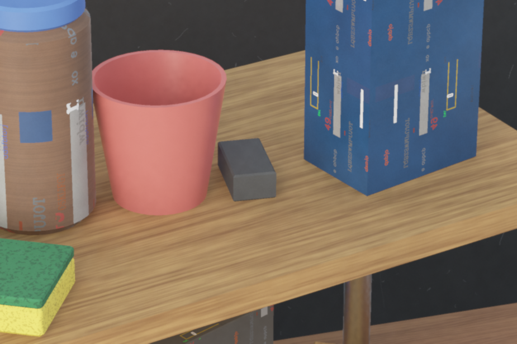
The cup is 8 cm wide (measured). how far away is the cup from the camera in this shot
153 cm
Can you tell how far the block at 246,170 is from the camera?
158 cm
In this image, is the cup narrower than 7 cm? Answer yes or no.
no
